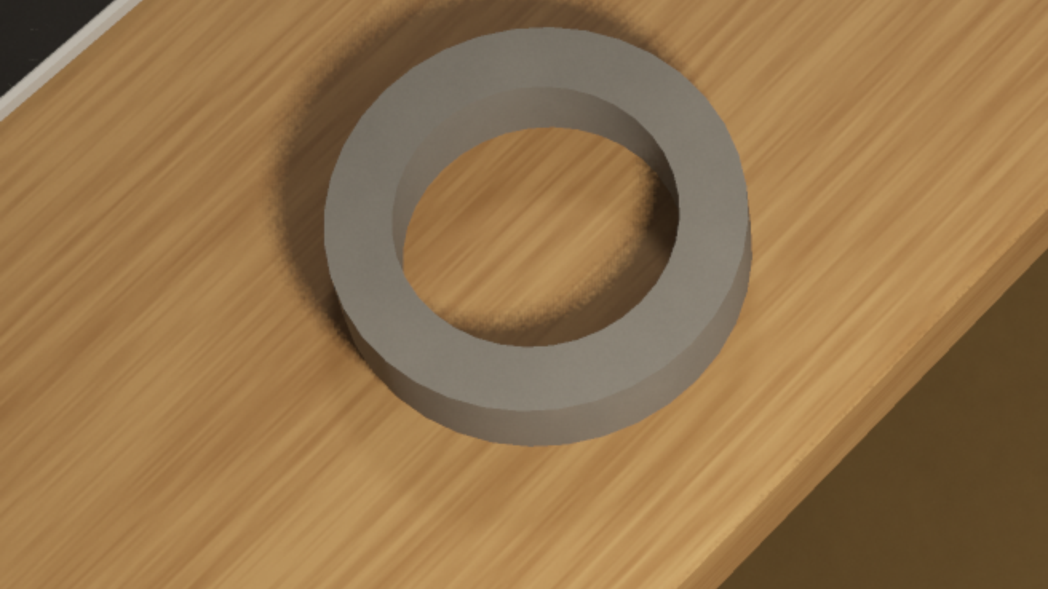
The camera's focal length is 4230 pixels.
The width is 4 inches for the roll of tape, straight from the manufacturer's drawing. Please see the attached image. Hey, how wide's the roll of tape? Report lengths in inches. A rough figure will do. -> 4 inches
